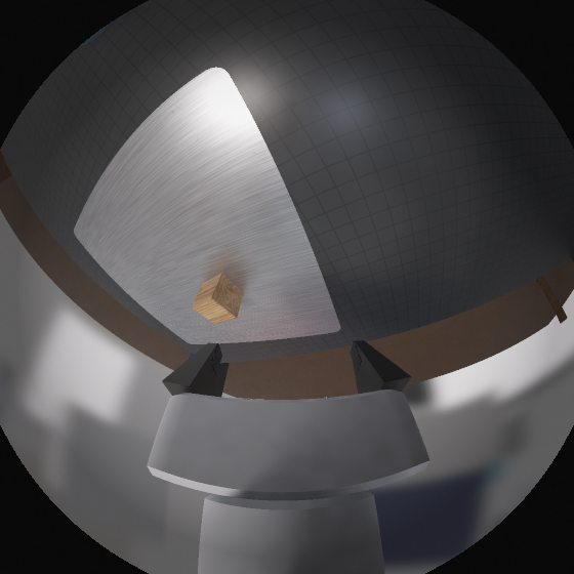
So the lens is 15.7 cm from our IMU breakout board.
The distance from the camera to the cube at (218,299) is 19.6 cm.
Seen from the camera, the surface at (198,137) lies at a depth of 10.8 cm.
